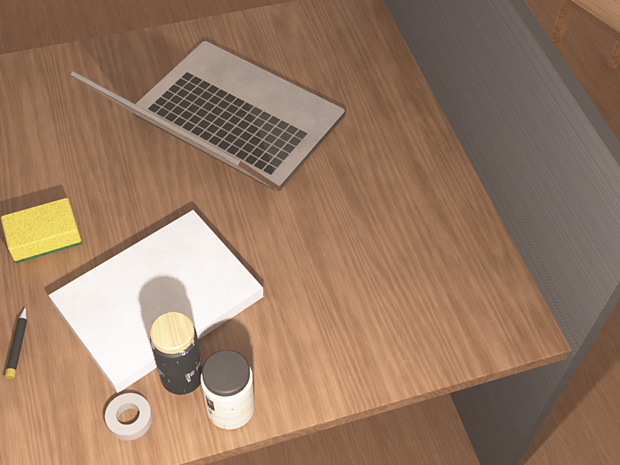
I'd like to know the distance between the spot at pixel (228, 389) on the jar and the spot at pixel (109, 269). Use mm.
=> Approximately 319 mm.
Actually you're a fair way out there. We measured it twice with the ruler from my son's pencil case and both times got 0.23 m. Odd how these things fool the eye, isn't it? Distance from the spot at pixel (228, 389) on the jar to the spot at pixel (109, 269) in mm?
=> 230 mm.
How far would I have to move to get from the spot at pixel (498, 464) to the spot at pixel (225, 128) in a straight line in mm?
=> Approximately 613 mm.
